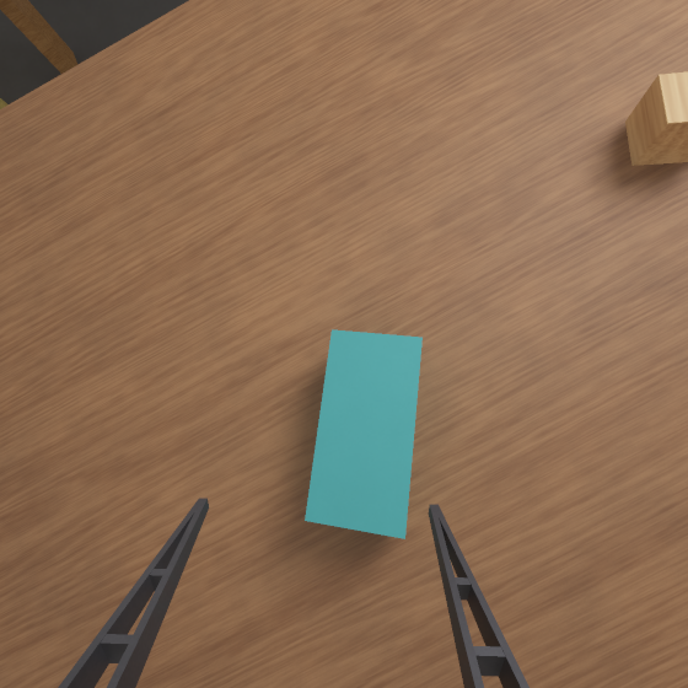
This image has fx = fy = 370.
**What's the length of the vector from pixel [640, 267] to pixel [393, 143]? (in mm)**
233 mm.

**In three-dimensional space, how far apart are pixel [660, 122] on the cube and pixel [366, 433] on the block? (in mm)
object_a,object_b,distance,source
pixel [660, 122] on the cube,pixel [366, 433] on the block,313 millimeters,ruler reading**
313 mm.

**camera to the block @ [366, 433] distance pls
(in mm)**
244 mm.

